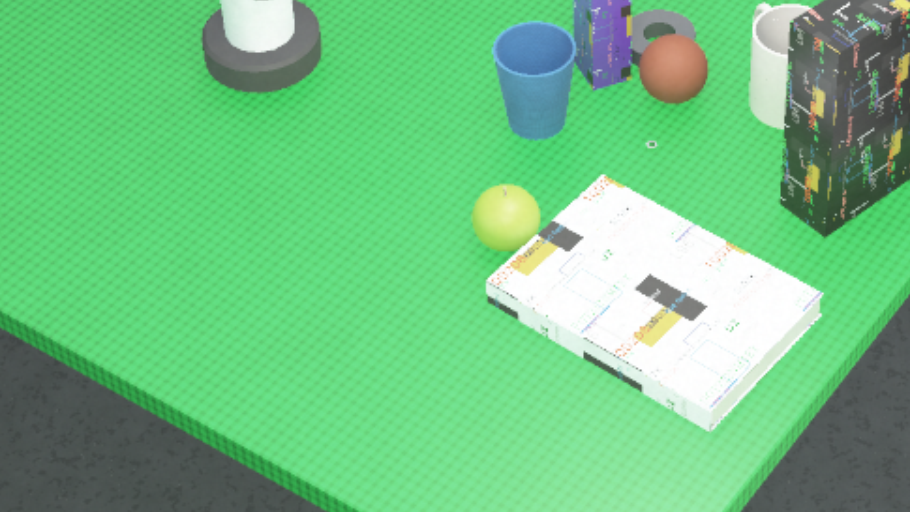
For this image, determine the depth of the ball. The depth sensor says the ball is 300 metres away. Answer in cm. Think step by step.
300 metres can't be right, so I'll go by the picture.
True size ≈ 6.4 cm
Edge pixels: (640, 69), (708, 69)
Size in pixels = 708 - 640 = 68 px
Focal length ≈ 2430 px
Distance = focal length * true size / size in pixels = 2430 * 6.4 / 68 = 228.7 cm
